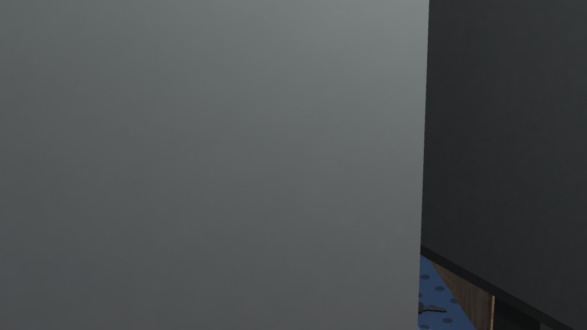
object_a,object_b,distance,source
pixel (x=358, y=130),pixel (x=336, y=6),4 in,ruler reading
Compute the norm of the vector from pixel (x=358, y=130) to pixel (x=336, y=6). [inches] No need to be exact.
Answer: 4 in
